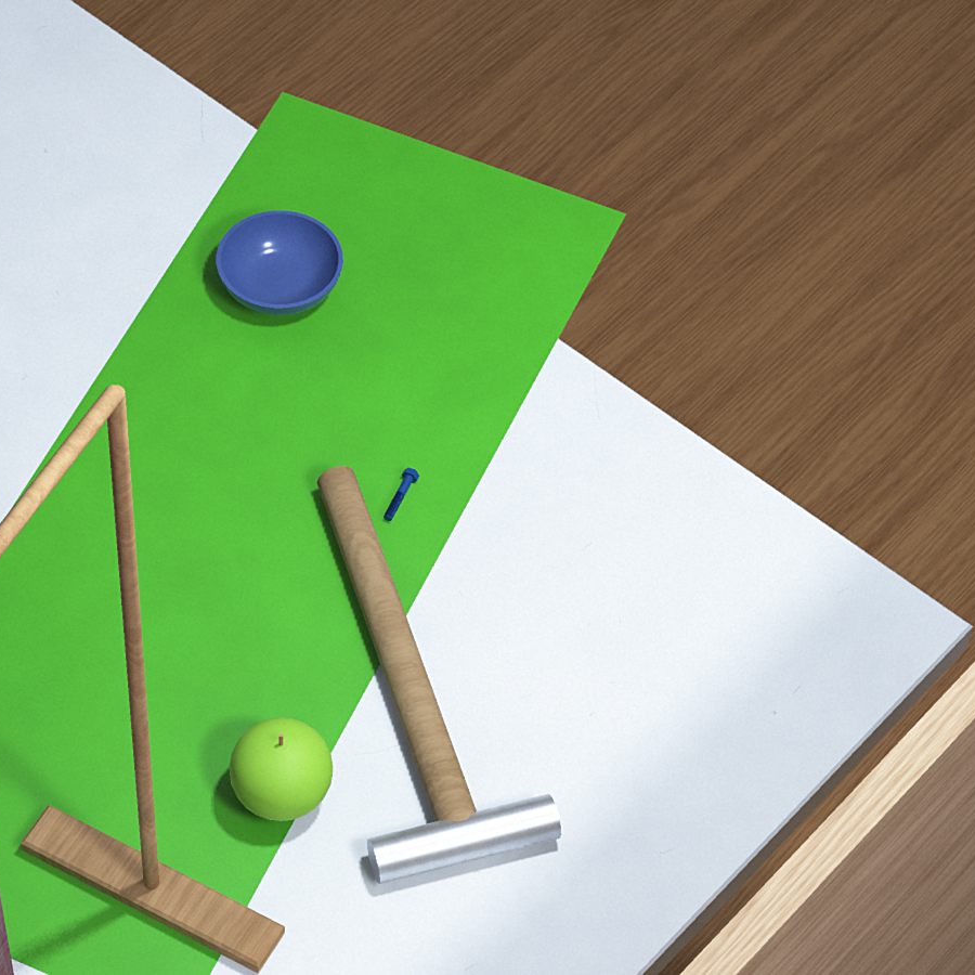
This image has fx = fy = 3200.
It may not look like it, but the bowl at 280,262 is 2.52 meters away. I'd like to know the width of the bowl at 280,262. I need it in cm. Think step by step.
Depth = 252.0 cm (as stated)
Edge pixels: (217, 262), (342, 262)
Size in the image = 342 − 217 = 125 px
Real size = depth × size in the image / focal length = 252.0 × 125 / 3200 = 9.8 cm
